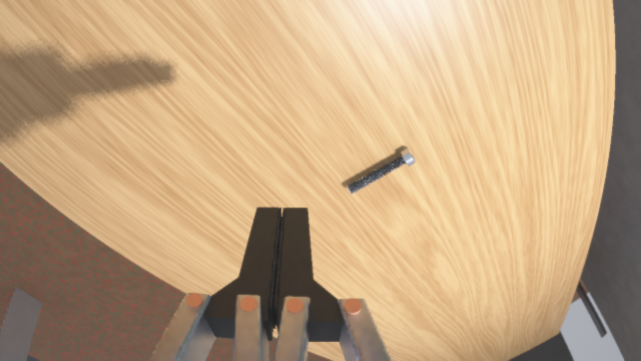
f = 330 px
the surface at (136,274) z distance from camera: 156.7 centimeters
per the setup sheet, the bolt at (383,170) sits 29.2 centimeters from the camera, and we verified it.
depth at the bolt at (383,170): 29.2 centimeters
